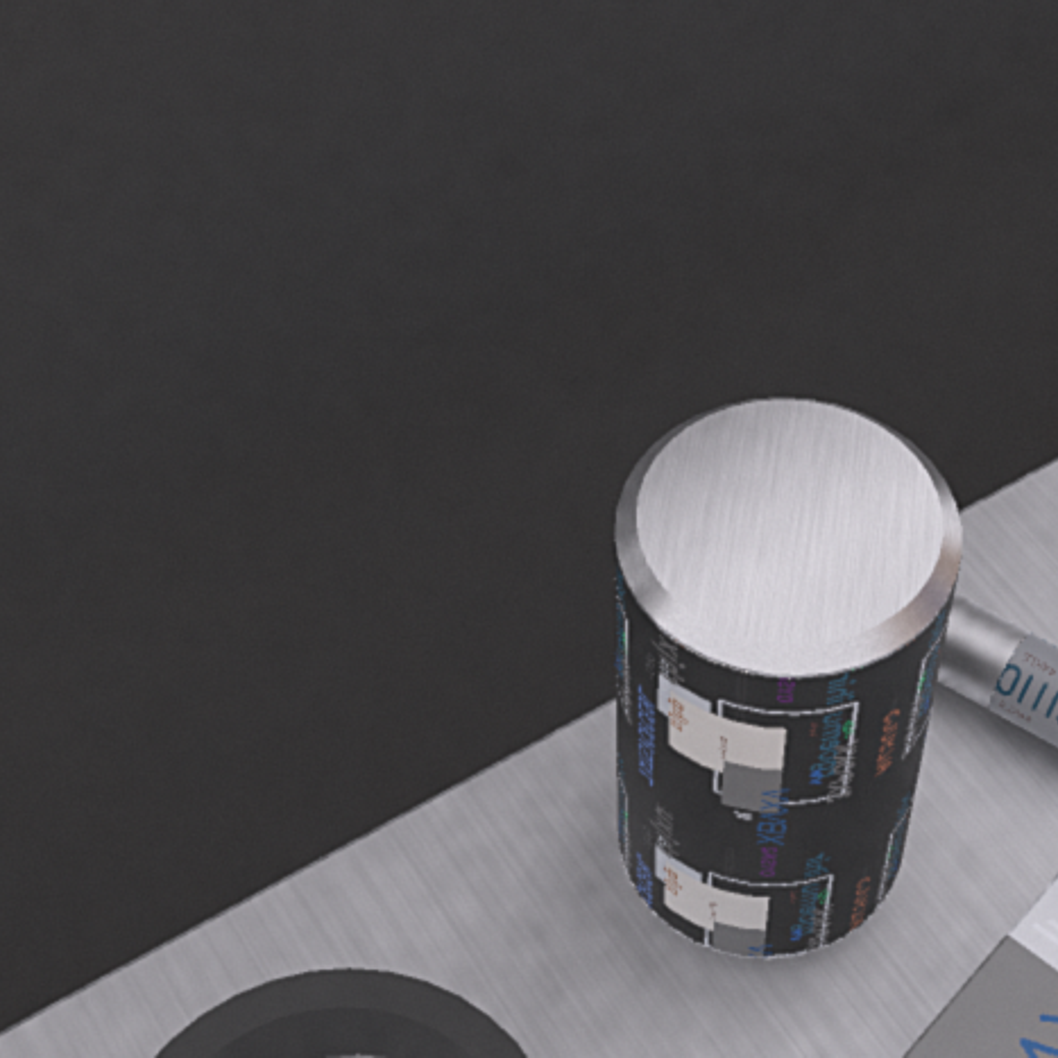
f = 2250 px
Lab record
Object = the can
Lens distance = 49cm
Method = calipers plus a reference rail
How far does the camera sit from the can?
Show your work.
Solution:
Depth ≈ 49.0 cm (given)
Answer: 49.0 cm
